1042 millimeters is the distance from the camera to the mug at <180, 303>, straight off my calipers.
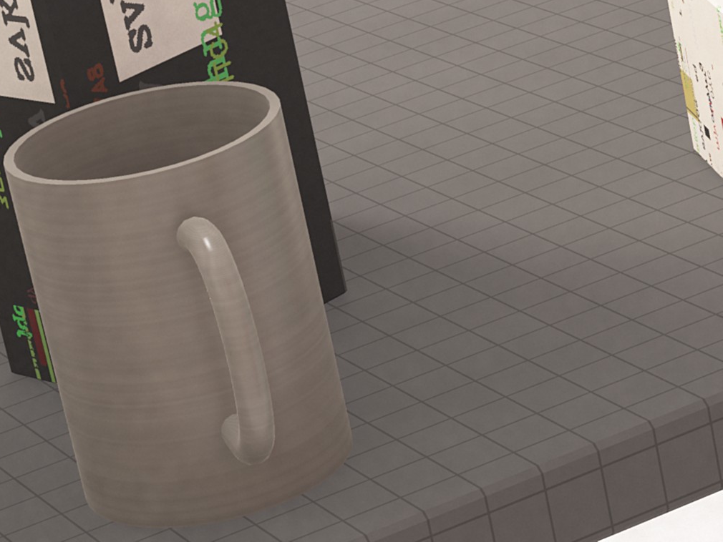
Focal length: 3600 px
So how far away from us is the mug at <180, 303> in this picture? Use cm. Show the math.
Distance from the camera ≈ 104.2 cm (as stated)
There's nothing to calculate: the depth is 104.2 cm.
